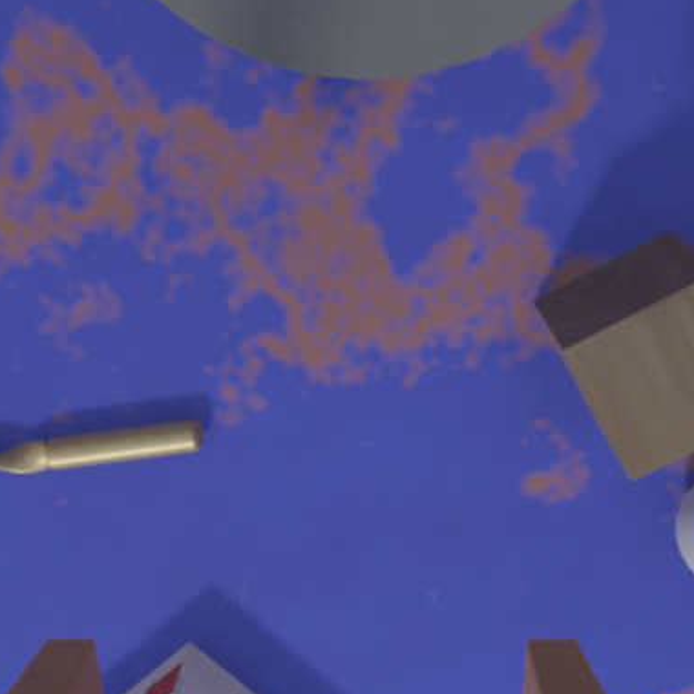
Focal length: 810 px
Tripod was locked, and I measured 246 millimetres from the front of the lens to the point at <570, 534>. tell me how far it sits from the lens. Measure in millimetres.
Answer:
246
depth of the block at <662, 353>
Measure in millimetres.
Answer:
184
